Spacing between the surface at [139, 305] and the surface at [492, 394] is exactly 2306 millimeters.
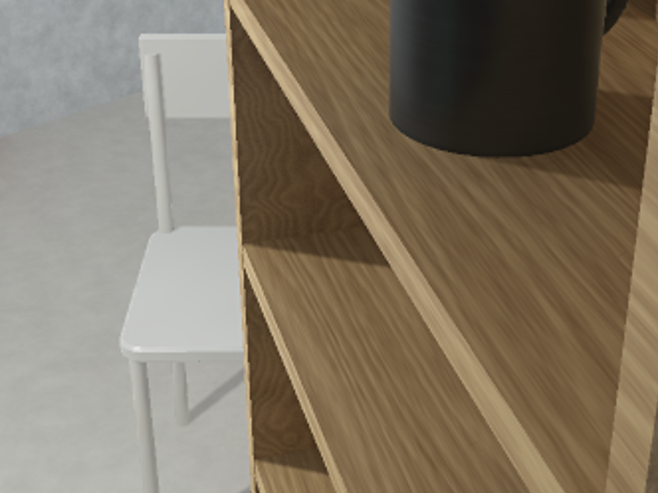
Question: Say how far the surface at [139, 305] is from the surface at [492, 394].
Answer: 2306 millimeters

